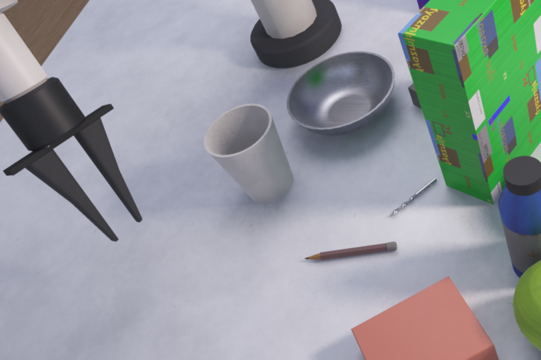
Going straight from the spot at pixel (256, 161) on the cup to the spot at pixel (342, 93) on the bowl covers 19.4 centimeters.
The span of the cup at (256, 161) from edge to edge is 7 centimeters.
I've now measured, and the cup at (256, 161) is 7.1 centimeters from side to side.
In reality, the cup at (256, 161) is 7.1 centimeters wide.
